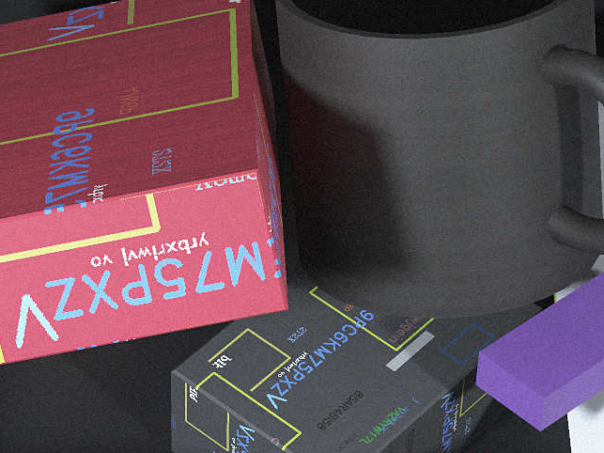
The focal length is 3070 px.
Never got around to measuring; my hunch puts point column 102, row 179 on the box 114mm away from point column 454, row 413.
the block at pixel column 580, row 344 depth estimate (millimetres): 849
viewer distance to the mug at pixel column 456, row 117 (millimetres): 825
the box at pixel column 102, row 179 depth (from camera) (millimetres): 792
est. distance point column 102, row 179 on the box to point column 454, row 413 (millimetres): 146
